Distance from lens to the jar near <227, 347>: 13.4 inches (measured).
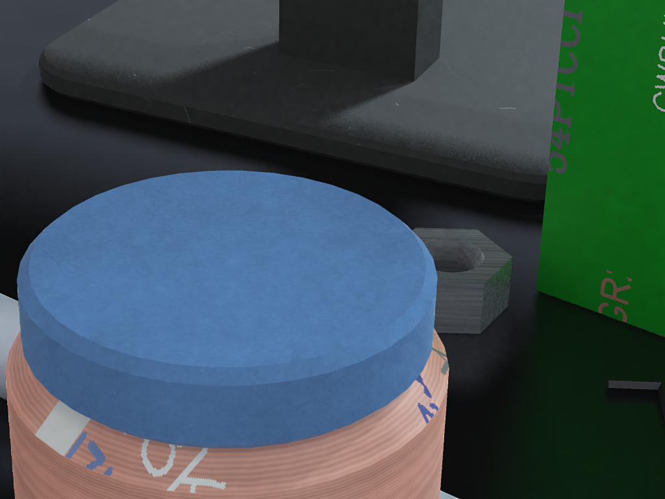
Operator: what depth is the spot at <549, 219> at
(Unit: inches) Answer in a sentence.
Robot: The distance from the camera to the spot at <549, 219> is 25.5 inches.
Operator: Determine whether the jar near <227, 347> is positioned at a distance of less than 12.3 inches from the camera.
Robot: No
